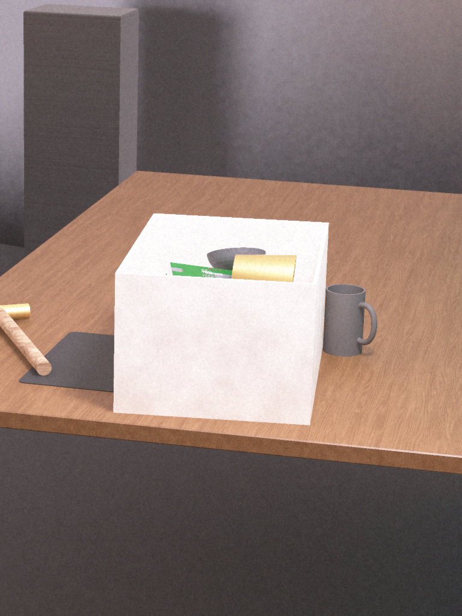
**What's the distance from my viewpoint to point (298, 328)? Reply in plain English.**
Depth: 2.52 m.

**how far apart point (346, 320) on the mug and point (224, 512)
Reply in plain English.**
Around 1.39 m, point to point.

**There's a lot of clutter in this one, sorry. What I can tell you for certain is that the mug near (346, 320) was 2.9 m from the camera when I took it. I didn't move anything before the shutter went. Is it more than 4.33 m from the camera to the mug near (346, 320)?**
no

